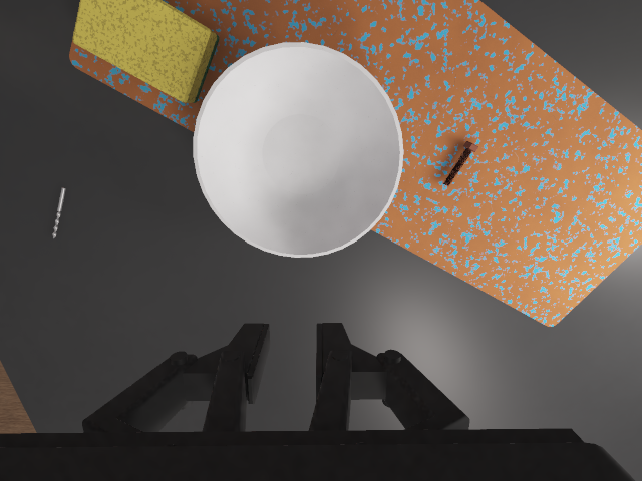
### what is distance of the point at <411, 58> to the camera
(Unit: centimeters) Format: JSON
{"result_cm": 27.5}

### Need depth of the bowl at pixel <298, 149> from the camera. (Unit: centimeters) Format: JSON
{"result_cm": 30}

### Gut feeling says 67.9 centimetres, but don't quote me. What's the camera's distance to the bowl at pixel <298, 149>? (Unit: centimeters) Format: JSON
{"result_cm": 30}

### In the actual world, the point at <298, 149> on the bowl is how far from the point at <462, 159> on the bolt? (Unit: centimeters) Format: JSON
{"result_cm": 15.9}

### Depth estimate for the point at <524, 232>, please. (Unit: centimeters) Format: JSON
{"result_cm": 34.3}

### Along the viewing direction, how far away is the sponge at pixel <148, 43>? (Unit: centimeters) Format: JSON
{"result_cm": 24.4}

